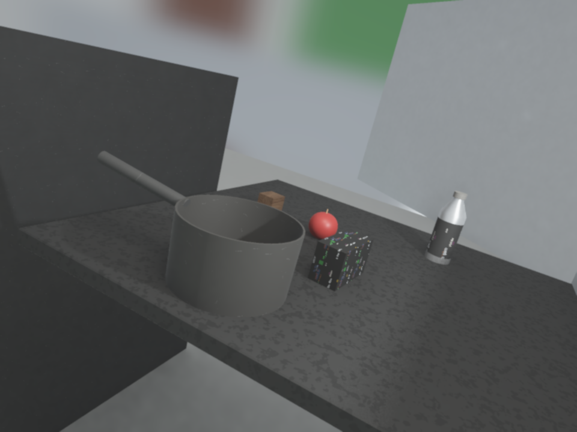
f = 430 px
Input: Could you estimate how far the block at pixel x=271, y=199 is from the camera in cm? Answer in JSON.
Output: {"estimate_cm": 106.8}
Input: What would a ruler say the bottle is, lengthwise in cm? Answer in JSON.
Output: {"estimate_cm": 17.6}
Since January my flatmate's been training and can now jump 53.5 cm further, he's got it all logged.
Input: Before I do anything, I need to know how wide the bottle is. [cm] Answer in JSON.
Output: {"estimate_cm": 5.8}
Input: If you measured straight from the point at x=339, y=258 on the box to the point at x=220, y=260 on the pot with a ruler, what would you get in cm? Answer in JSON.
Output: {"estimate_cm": 24.6}
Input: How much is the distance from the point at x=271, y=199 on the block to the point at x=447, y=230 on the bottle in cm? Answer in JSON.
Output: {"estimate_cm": 42.5}
